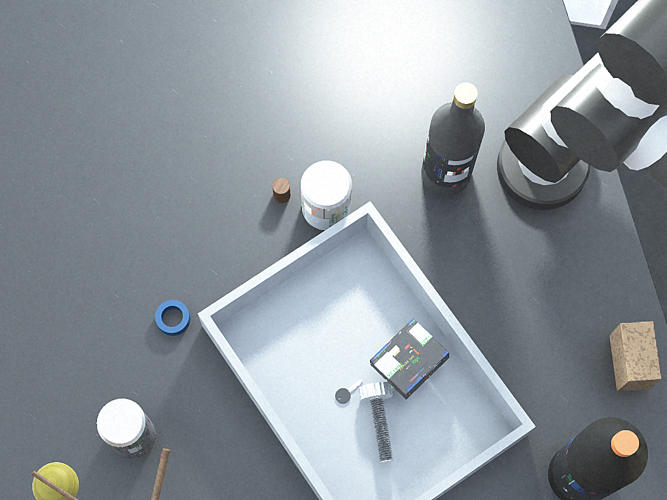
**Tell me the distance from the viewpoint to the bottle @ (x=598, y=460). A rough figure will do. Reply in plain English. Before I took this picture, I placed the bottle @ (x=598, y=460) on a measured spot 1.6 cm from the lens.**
I think there's been a mix-up: it looks like 1.6 m, not 1.6 cm.

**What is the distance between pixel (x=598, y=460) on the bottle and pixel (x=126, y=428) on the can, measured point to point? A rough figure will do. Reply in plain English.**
Roughly 0.6 m in a straight line.

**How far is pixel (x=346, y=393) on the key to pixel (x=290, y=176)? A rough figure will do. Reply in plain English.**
About 0.3 m, straight-line.

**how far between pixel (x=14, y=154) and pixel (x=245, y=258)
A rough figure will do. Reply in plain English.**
It comes to 0.4 m.

